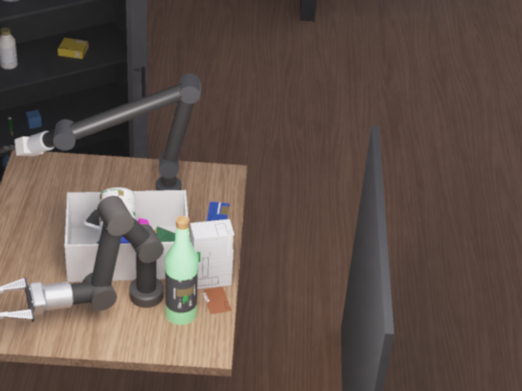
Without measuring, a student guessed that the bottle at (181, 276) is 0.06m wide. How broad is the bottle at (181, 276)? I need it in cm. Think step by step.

Distance from the camera ≈ 256.3 cm
Edge pixels: (165, 270), (197, 270)
Apparent span = 197 - 165 = 32 px
Focal length ≈ 1110 px
Actual span = distance from the camera · apparent span / focal length = 256.3 · 32 / 1110 = 7.4 cm
